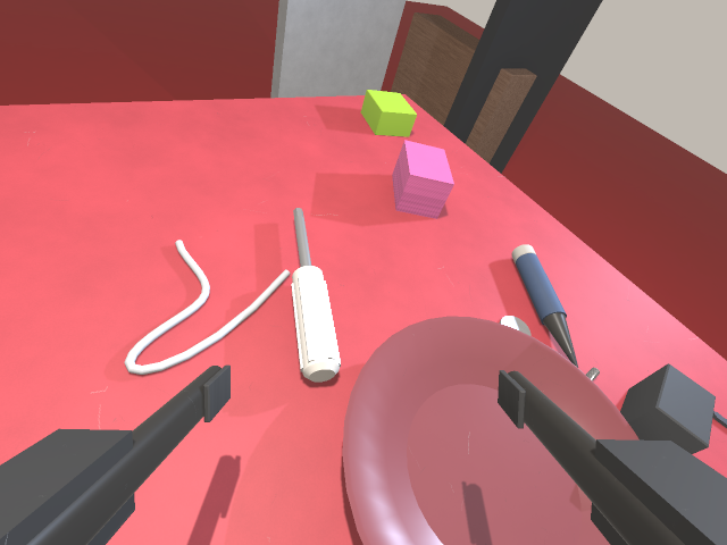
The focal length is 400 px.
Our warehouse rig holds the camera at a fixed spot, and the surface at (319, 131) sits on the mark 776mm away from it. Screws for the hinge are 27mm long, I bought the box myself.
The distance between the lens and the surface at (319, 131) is 776mm.
